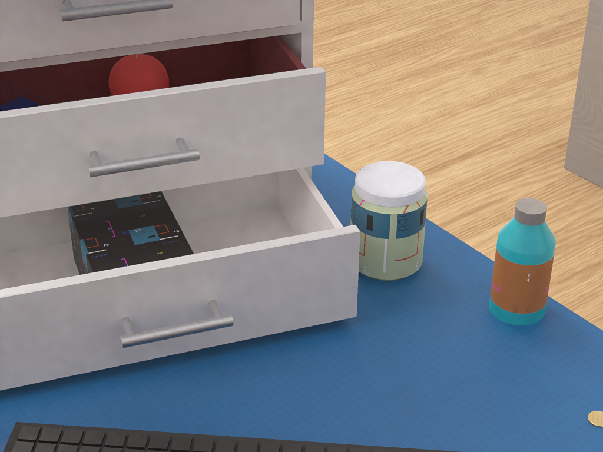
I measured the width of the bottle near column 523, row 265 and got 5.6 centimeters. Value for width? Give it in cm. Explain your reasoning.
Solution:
Real span = 5.6 cm (from the question)
Answer: 5.6 cm
